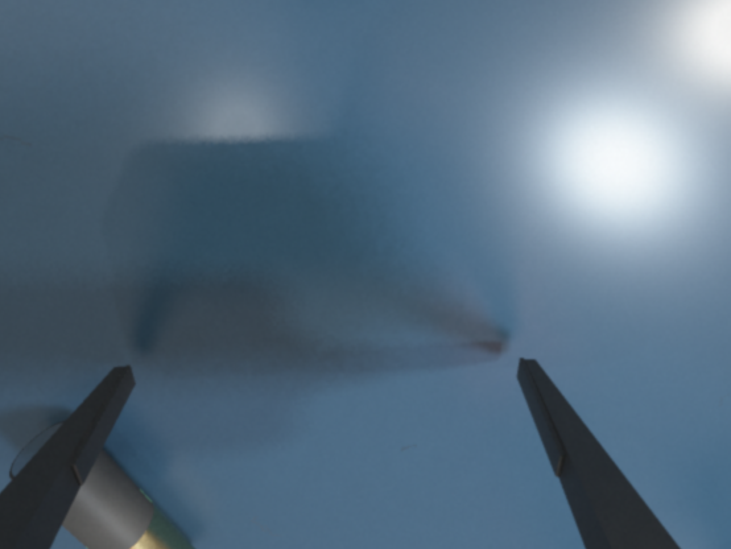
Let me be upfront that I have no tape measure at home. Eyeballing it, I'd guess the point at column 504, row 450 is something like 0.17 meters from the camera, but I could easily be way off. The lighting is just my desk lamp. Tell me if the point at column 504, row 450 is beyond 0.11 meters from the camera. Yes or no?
Yes.
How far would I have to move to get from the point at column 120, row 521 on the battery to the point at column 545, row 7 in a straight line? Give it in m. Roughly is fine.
~0.18 meters.
